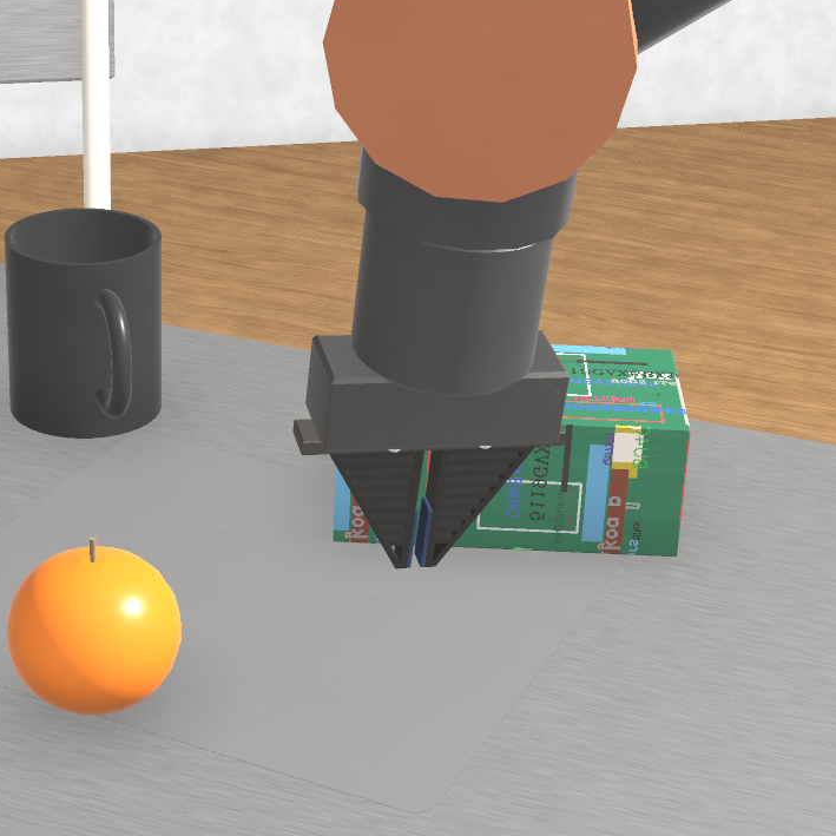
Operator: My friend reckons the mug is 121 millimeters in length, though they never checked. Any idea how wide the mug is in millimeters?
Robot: 76 mm
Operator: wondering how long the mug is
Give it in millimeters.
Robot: 122 mm
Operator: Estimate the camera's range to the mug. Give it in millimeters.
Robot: 1109 mm
